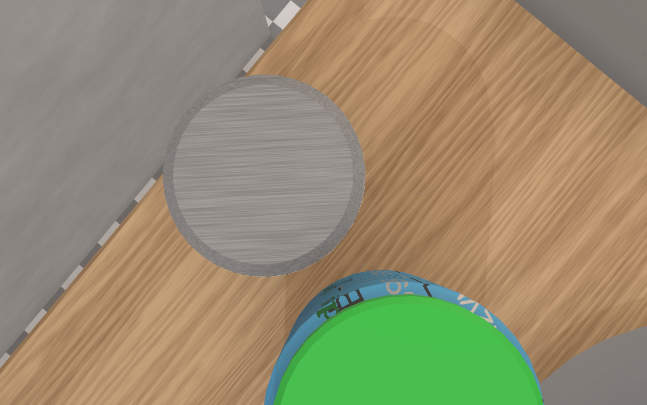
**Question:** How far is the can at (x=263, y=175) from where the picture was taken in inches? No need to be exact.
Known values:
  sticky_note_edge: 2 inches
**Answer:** 12 inches

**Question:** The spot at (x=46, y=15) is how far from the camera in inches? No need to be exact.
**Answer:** 24 inches

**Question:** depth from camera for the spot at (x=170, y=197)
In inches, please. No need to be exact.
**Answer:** 12 inches

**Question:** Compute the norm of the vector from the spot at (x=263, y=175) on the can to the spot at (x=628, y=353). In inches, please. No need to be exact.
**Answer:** 8 inches

